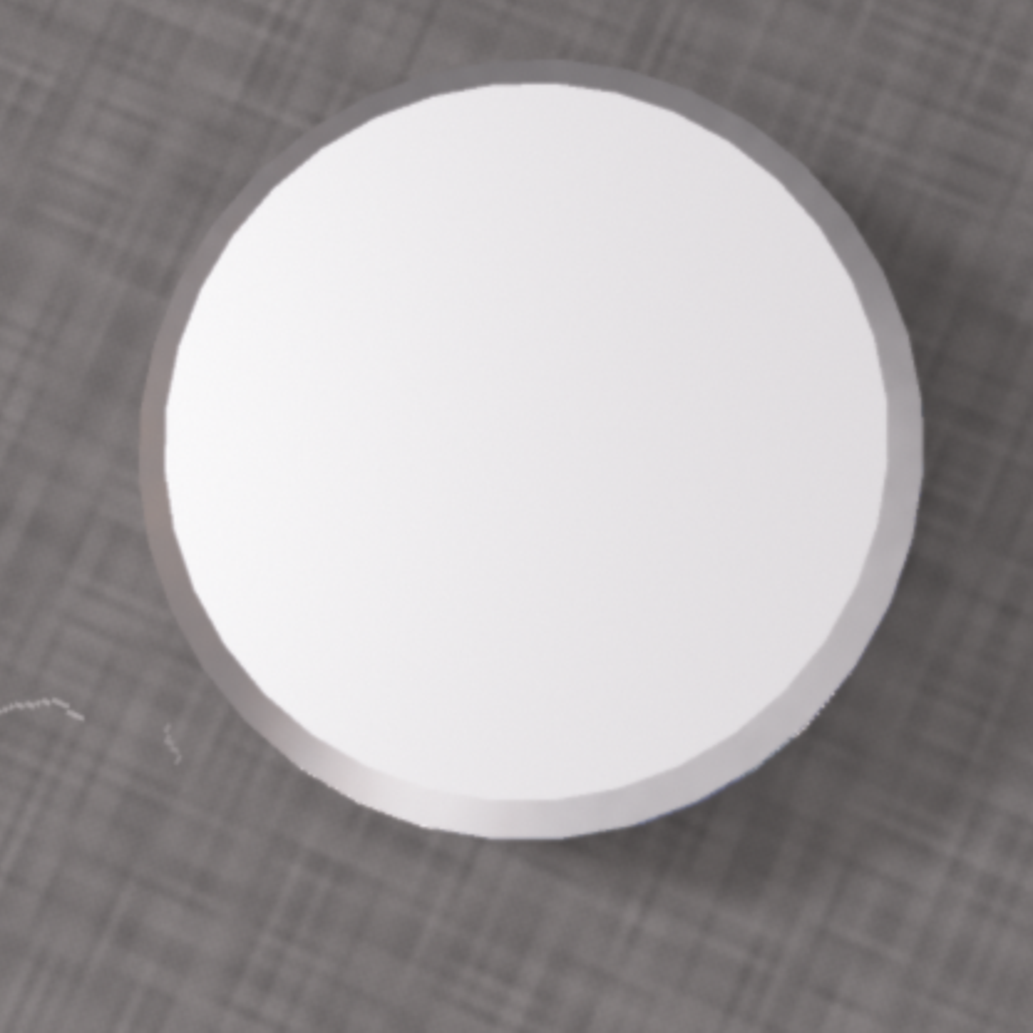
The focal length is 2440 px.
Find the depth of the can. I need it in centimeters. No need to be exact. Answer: 26
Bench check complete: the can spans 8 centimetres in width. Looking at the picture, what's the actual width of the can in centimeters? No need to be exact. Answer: 8
